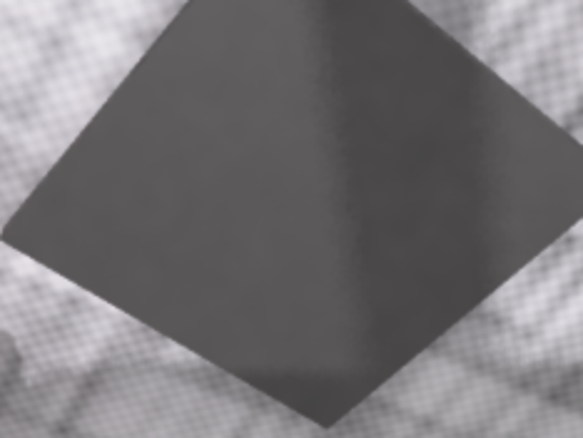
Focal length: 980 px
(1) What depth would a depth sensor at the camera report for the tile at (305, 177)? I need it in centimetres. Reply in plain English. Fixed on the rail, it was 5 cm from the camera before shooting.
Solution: The scene depth at the tile at (305, 177) is 5 cm.
